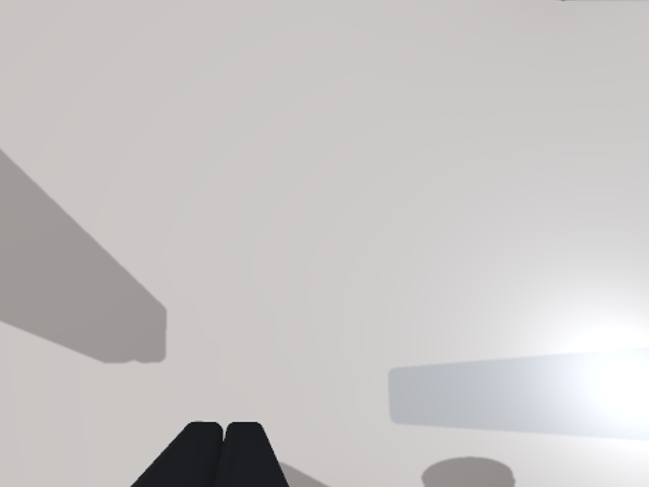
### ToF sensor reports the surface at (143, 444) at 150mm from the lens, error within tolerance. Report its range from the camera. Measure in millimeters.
150mm.

